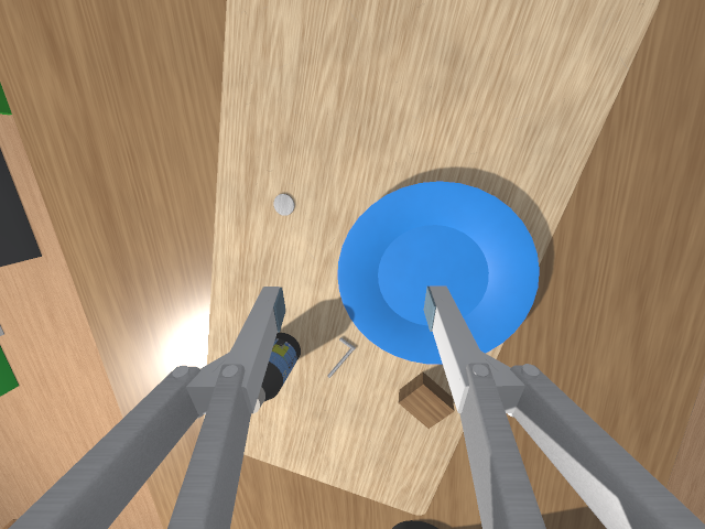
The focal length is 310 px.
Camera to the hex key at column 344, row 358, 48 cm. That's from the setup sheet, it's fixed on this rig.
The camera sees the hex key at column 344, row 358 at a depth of 48 cm.
